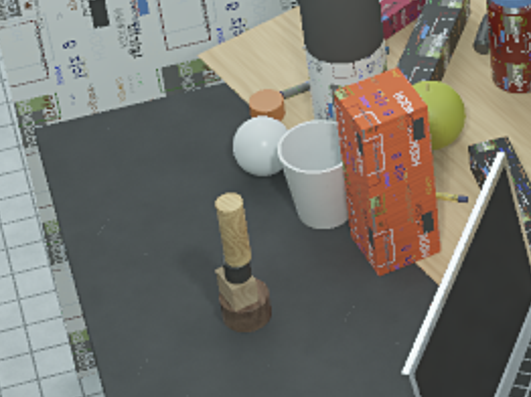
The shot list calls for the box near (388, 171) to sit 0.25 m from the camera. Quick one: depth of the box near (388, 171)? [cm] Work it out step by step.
Real size ≈ 9.4 cm
Endpoints: (345, 176), (432, 165)
Size in pixels = √((432 - 345)² + (176 - 165)²) = 88 px
Focal length ≈ 2590 px
Depth = focal length · real size / size in pixels = 2590 · 9.4 / 88 = 276.7 cm
